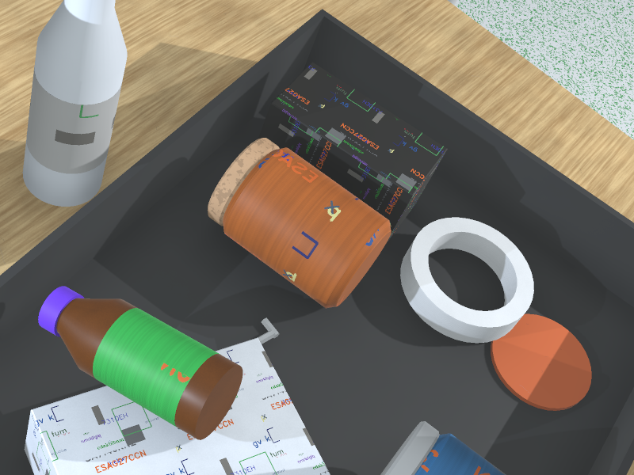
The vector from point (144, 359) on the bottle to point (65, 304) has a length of 7.1 centimeters.
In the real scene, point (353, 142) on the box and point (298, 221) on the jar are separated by 9.4 centimeters, point to point.
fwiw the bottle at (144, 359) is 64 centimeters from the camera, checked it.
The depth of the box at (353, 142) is 82.8 centimeters.
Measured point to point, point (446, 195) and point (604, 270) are 14.8 centimeters apart.
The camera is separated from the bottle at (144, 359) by 64 centimeters.
